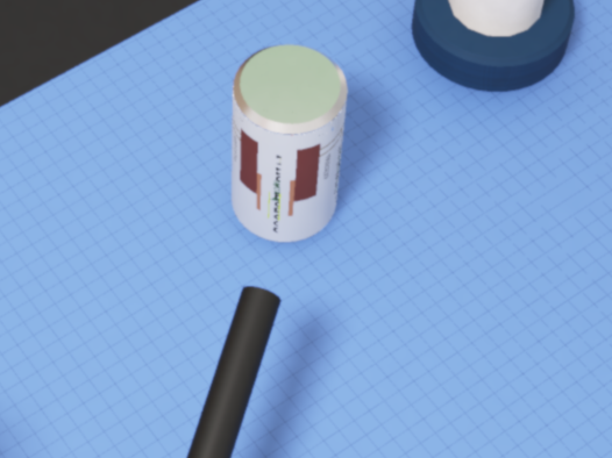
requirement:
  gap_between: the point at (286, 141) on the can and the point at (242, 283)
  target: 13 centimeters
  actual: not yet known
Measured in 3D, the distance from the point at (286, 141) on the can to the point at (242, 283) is 11.7 centimeters.
